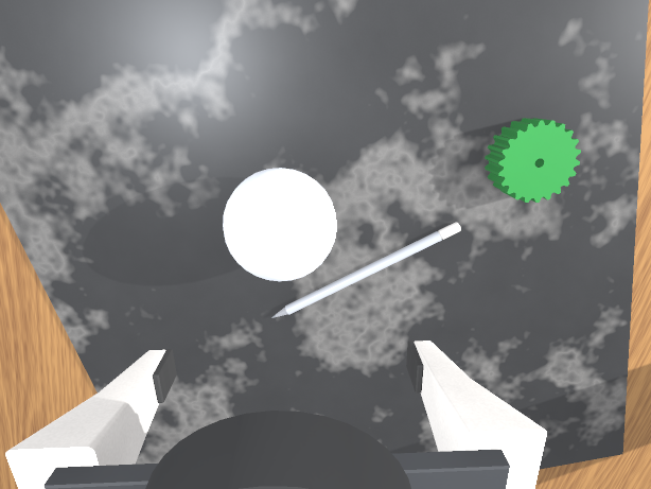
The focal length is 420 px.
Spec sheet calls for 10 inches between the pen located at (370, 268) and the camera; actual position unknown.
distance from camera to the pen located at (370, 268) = 11.4 inches
